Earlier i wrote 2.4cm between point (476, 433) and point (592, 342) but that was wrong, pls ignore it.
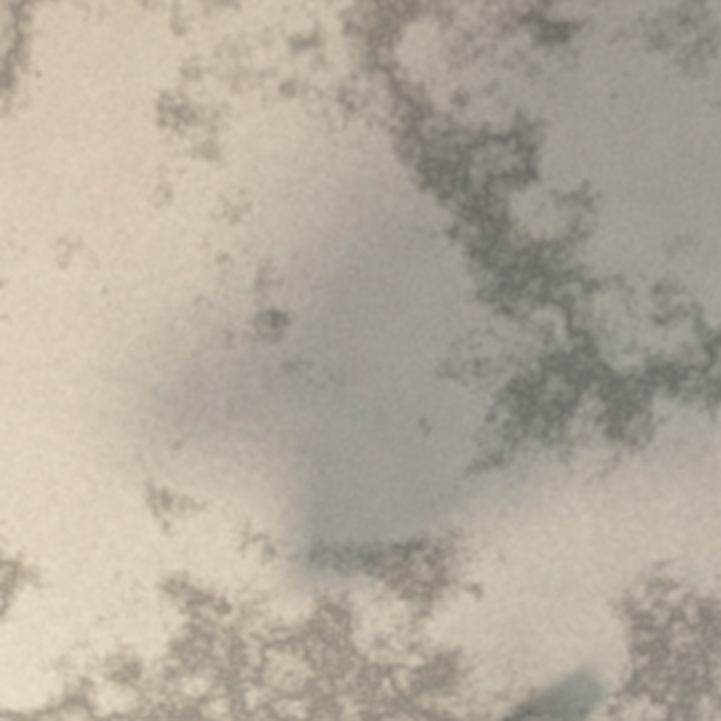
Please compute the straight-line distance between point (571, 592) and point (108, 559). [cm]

around 10.8 cm

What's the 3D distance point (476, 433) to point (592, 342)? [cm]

around 3.1 cm

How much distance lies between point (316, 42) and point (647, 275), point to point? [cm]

around 8.4 cm

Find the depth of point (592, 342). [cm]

around 19.3 cm

